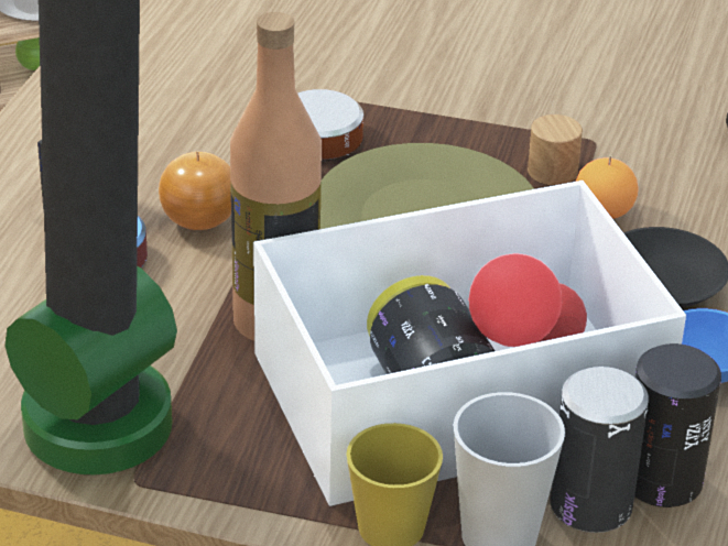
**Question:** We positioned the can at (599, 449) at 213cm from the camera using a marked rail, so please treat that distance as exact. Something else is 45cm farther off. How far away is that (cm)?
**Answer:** 258cm

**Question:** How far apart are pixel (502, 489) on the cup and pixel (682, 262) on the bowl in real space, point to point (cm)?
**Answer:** 63cm

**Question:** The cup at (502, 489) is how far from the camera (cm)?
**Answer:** 209cm

